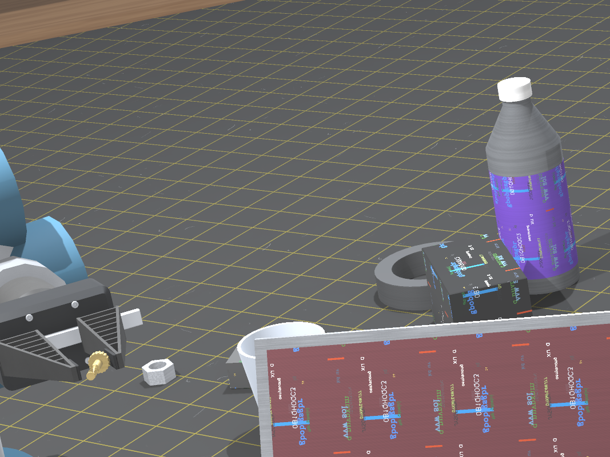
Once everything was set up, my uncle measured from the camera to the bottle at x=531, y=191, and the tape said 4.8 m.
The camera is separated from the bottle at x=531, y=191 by 4.8 m.
